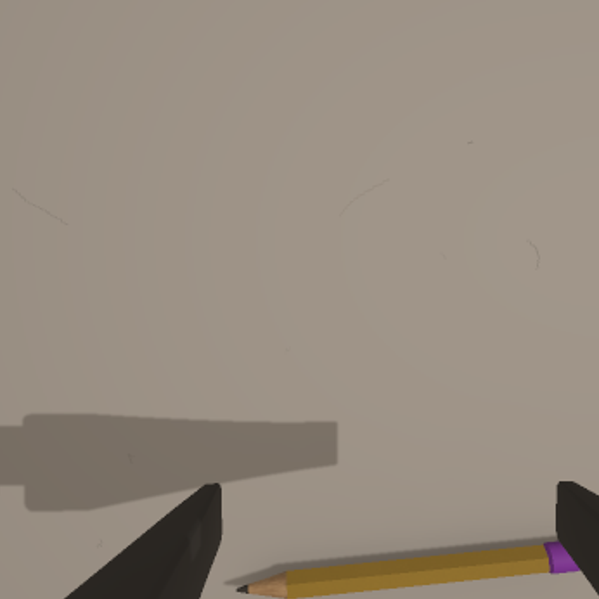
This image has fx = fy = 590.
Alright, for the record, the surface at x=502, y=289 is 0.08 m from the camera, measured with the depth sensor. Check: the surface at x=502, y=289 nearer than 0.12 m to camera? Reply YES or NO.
YES
